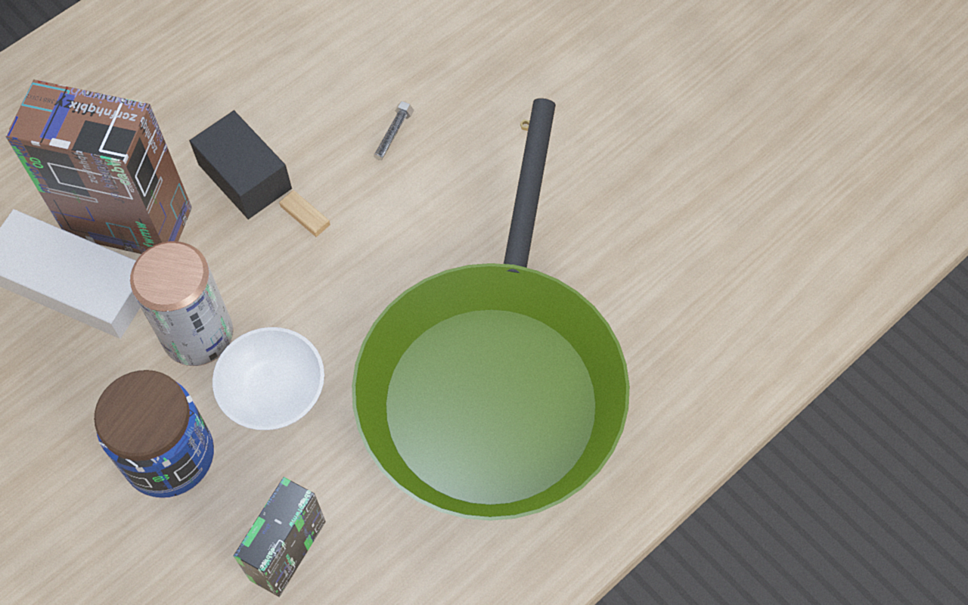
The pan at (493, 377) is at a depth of 117.2cm.
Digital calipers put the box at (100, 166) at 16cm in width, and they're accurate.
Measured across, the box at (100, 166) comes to 16cm.
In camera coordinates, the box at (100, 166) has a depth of 109.2cm.
